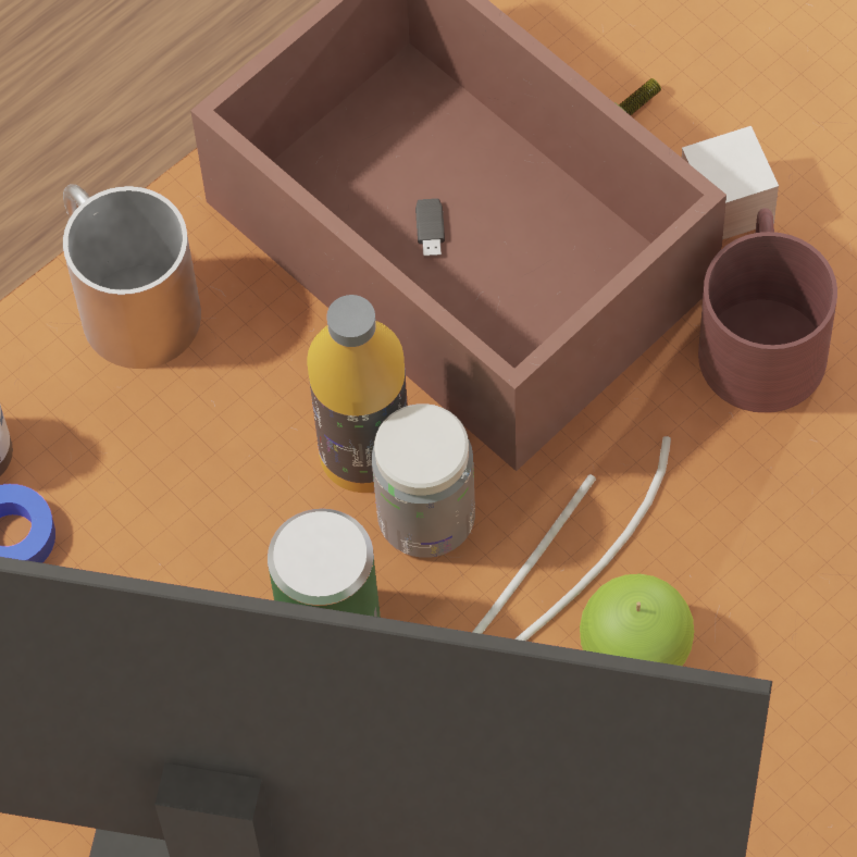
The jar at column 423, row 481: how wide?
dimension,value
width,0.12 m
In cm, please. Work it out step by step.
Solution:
Physical size ≈ 12.0 cm (given)
Answer: 12.0 cm
